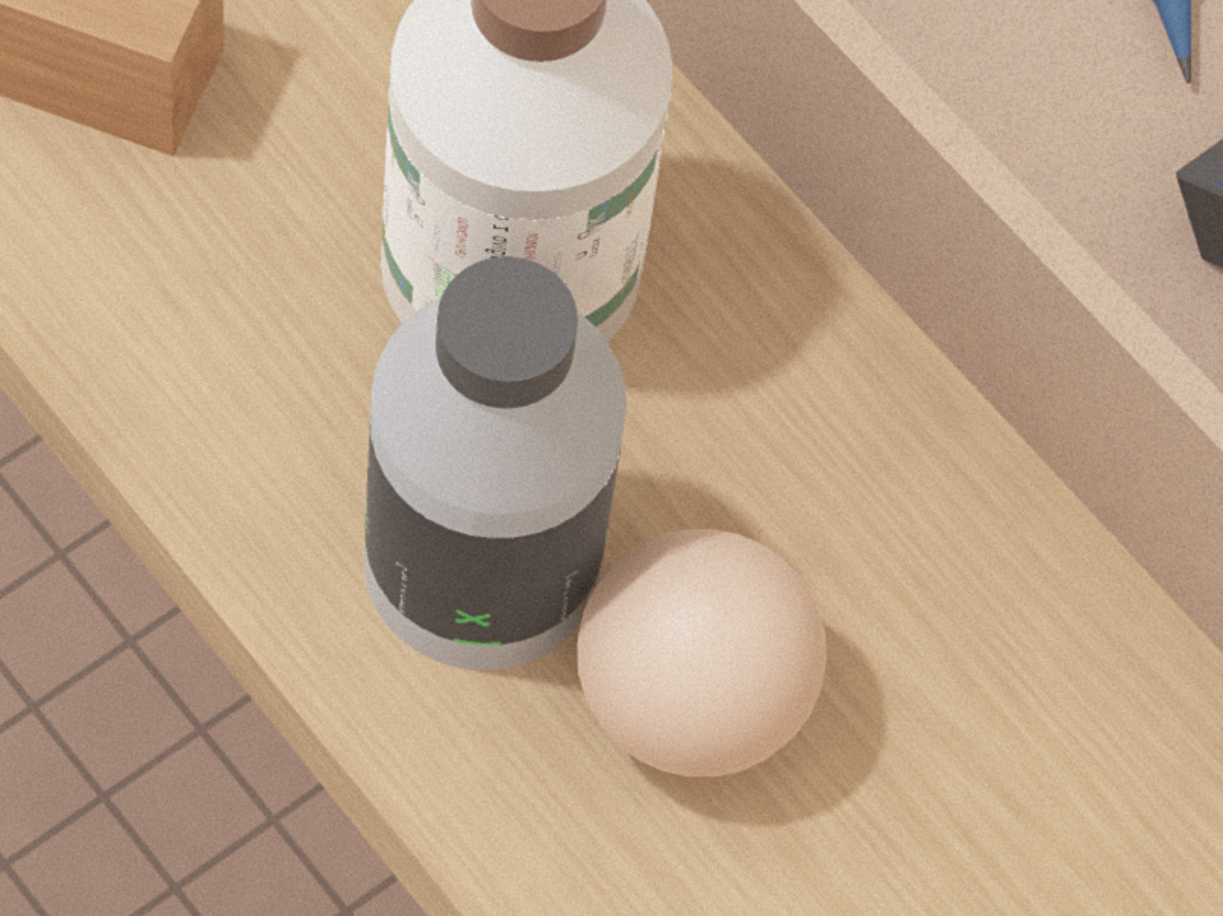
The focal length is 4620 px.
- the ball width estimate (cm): 6
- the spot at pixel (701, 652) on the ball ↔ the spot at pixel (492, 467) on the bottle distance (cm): 7
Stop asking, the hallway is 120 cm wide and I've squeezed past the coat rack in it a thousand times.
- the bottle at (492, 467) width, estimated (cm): 5
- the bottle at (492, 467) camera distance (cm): 100
